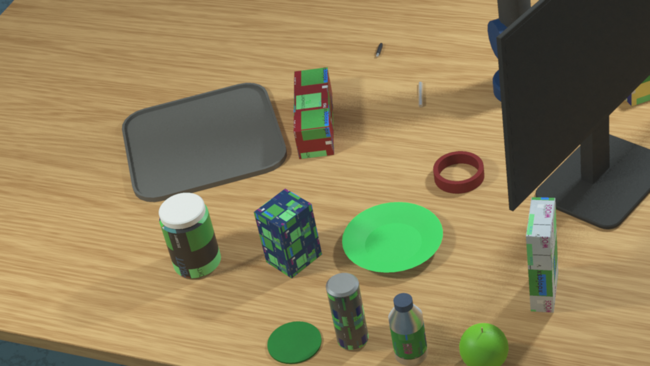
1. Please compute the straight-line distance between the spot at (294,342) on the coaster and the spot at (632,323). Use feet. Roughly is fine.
2
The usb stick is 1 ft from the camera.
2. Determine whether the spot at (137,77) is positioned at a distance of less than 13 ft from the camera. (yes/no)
yes
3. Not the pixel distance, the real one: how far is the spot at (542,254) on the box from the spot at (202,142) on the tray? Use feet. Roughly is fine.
3
